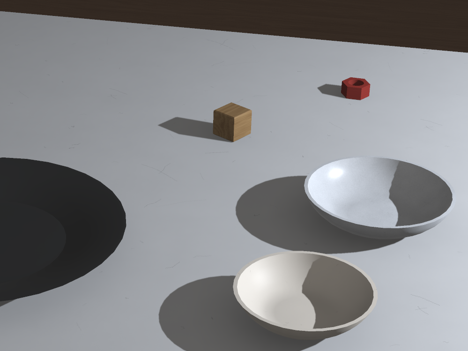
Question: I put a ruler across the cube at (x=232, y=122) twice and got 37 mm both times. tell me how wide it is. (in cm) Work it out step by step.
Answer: Physical size ≈ 3.7 cm (from the question)
No estimate is needed, so the answer is 3.7 cm.
